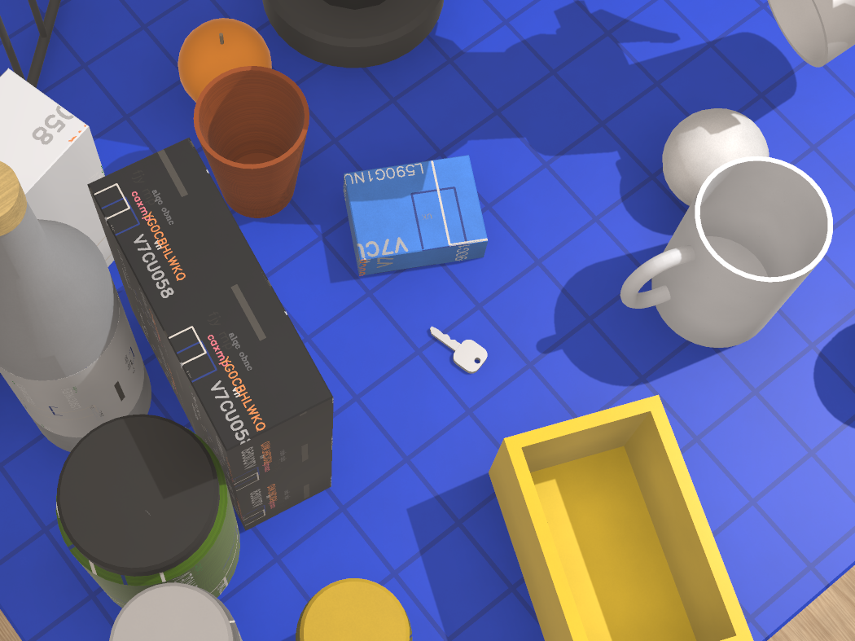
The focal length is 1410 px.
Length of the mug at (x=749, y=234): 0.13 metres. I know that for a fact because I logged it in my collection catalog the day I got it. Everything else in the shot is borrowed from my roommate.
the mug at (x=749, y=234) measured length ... 0.13 metres.
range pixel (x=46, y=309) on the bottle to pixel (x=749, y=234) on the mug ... 0.467 metres.
